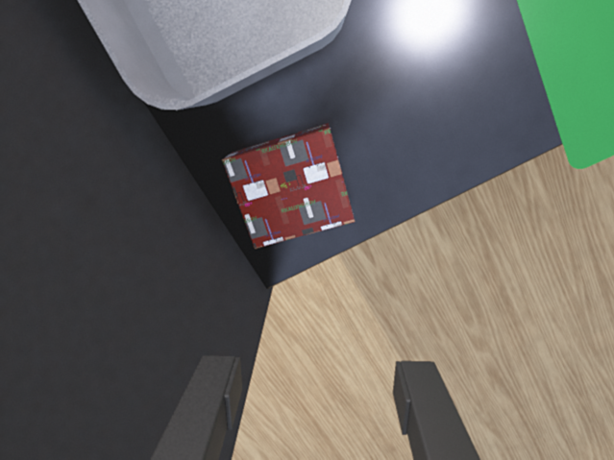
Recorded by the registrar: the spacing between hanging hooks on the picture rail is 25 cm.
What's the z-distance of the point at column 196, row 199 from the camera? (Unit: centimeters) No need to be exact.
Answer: Approx. 37 cm
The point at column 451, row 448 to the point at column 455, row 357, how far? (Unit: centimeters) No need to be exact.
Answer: Approx. 123 cm
